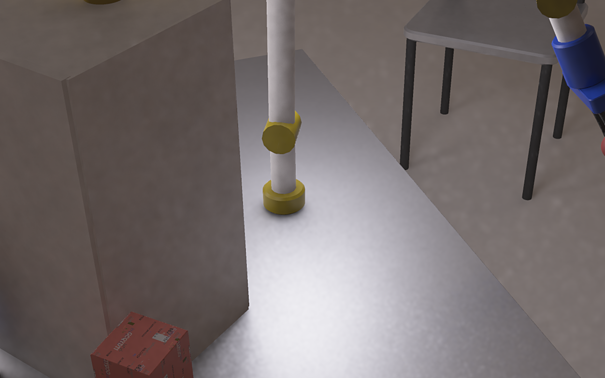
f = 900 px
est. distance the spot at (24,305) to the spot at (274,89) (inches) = 19.7
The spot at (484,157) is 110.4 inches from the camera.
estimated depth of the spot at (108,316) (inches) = 41.4
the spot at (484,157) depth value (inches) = 110.4
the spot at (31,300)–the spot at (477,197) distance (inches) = 67.7
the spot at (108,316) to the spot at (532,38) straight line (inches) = 67.5
